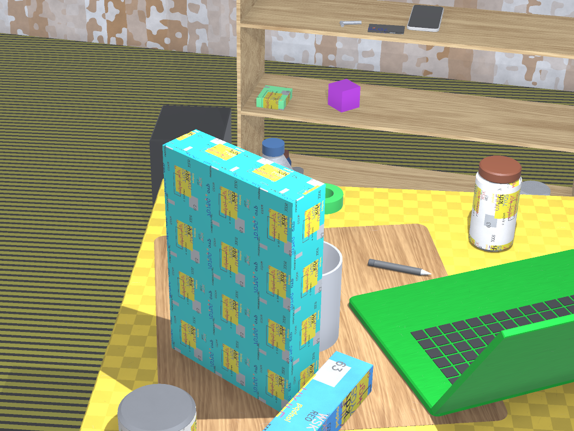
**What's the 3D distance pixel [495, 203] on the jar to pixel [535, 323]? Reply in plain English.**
Around 445 mm, point to point.

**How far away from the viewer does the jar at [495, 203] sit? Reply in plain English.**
Approximately 1490 mm.

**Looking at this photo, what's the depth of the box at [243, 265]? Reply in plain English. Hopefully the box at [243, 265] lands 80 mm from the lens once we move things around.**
About 1179 mm from the camera.

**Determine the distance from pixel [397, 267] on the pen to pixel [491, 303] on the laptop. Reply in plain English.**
The distance is about 141 mm.

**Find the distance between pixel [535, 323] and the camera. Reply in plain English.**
Estimated at 1064 mm.

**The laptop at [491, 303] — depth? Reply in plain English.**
It's about 1407 mm away.

